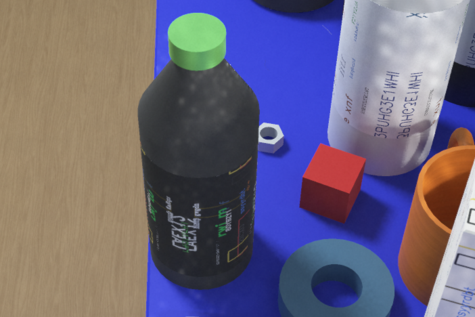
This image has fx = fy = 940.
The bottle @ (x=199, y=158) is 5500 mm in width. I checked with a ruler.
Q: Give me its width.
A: About 66 mm, going by the photo. Is 5500 mm a typo?
